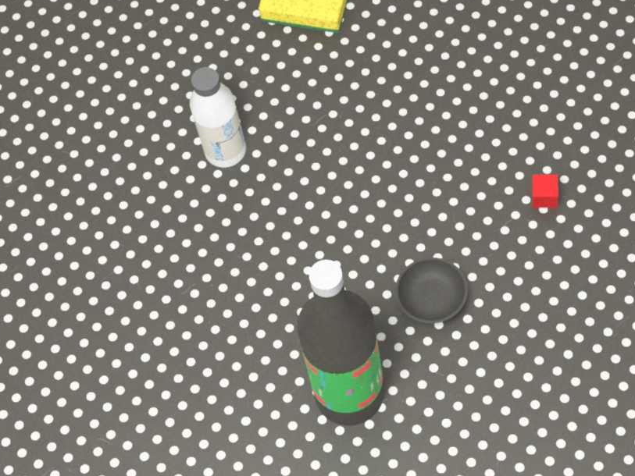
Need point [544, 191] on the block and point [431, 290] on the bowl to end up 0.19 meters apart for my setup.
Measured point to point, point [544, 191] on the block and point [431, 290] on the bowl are 0.17 meters apart.
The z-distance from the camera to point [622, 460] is 1.71 meters.
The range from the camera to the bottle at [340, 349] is 1.58 meters.
